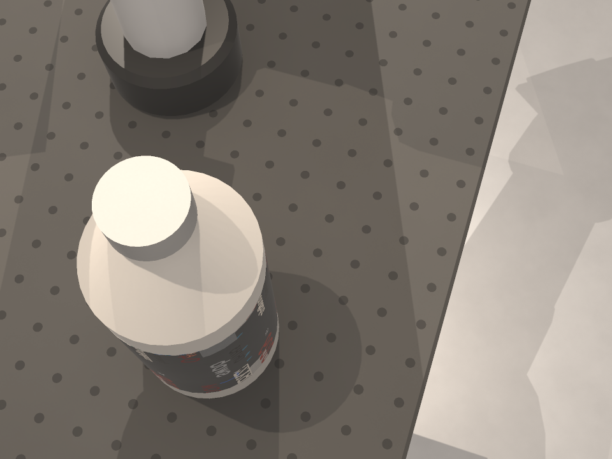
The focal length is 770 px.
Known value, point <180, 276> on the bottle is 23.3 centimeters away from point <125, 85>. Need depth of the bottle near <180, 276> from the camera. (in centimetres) 31.8
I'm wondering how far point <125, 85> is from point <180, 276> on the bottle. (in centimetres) 23.3
